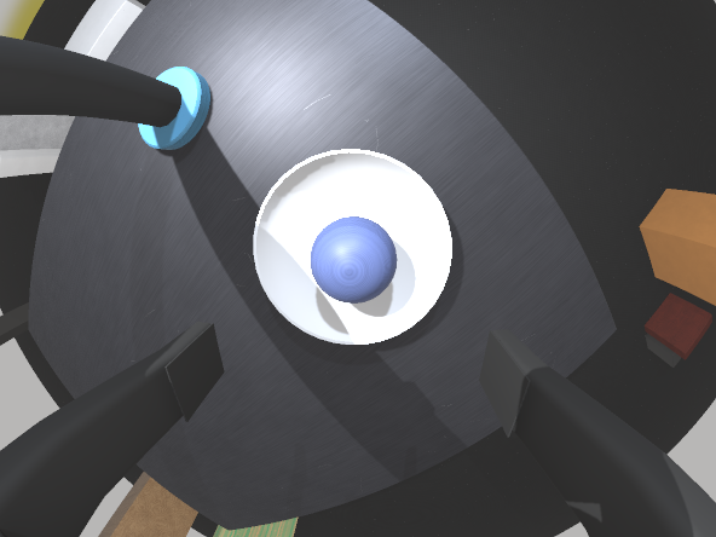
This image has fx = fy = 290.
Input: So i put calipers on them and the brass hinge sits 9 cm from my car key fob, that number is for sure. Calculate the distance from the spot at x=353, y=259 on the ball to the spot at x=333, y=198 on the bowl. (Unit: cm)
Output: Approximately 8 cm.
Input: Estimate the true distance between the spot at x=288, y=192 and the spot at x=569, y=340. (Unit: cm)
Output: ~34 cm
